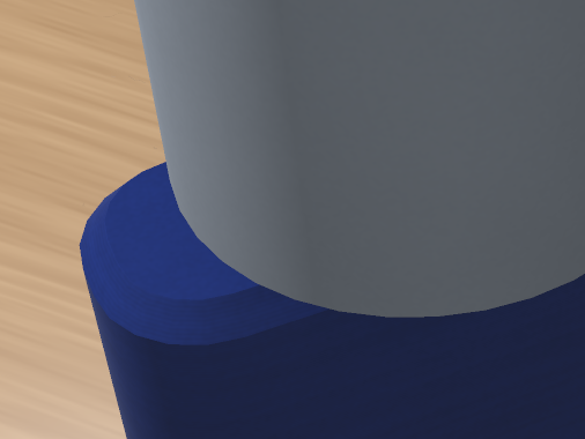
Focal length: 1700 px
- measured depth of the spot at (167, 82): 17.7cm
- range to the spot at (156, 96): 18.5cm
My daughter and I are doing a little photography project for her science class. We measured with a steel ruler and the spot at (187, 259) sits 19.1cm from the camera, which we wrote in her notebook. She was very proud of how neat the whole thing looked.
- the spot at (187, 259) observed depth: 19.1cm
